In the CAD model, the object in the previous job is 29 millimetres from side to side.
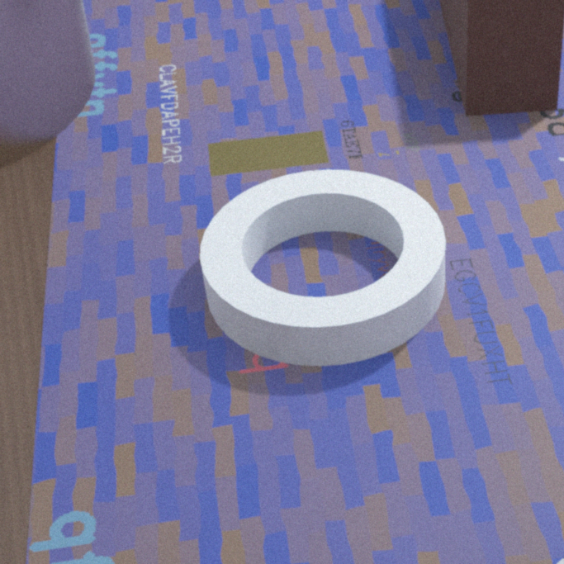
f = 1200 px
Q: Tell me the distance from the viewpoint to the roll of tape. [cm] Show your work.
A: Actual span ≈ 11.1 cm
Opposite edges: (201, 267), (444, 267)
Apparent span = 444 − 201 = 243 px
Depth = focal length × actual span / apparent span = 1200 × 11.1 / 243 = 54.8 cm
